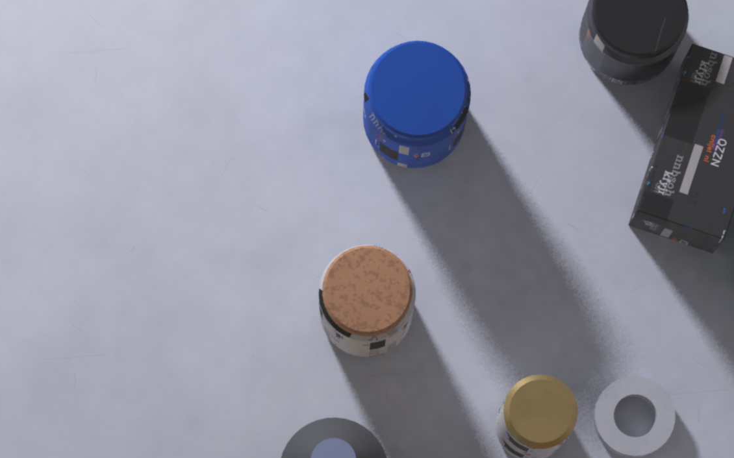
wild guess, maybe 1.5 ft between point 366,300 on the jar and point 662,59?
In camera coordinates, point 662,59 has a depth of 8.2 ft.
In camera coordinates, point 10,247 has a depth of 8.4 ft.
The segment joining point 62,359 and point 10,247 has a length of 0.3 ft.
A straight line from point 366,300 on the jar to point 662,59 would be 1 ft long.
